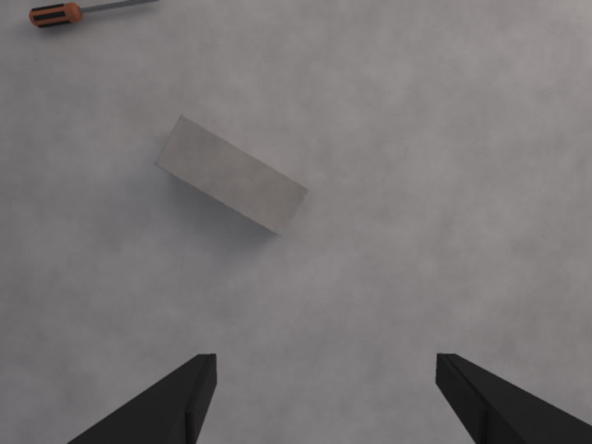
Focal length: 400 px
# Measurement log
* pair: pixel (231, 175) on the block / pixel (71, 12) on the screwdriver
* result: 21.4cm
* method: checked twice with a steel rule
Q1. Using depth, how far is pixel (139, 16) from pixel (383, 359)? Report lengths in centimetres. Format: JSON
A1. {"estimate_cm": 43}

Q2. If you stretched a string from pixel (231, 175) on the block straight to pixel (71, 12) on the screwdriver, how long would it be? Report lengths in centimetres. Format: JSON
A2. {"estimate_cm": 21.4}

